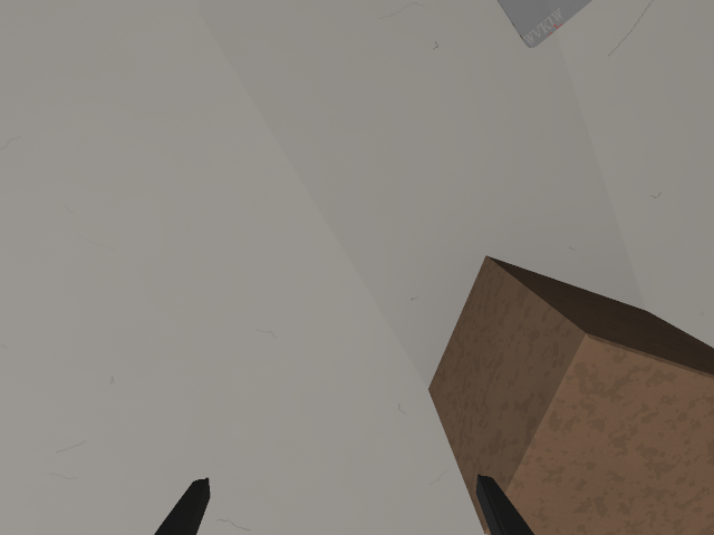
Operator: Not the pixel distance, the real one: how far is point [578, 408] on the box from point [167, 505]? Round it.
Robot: 19 cm.
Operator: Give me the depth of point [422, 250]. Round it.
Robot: 20 cm.
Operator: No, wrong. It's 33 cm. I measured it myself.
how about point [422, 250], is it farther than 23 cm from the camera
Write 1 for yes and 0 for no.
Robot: 1
